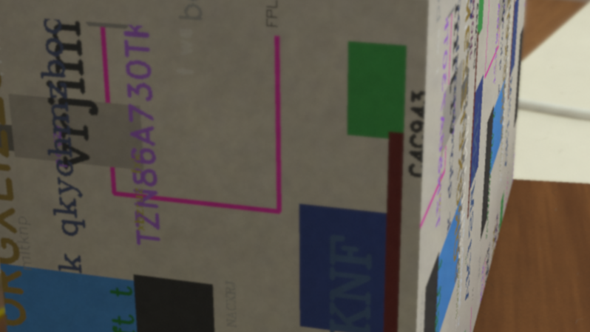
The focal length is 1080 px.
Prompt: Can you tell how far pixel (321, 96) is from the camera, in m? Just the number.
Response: 0.146

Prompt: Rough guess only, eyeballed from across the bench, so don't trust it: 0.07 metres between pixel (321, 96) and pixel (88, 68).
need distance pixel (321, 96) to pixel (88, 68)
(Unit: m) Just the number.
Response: 0.034

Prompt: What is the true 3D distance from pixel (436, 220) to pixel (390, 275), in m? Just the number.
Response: 0.016

